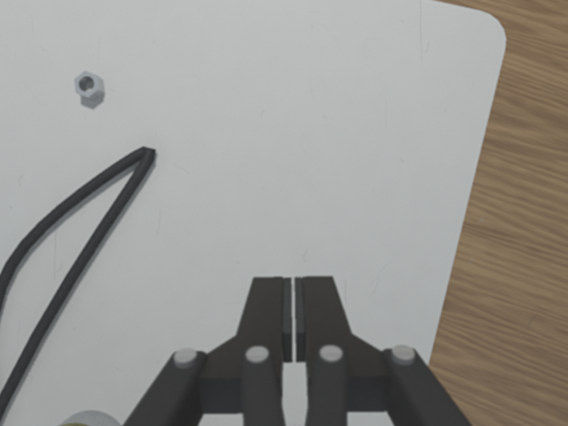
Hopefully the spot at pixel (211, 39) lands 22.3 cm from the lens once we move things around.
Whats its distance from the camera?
22.8 cm
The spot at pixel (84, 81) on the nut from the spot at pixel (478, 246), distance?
22.7 cm
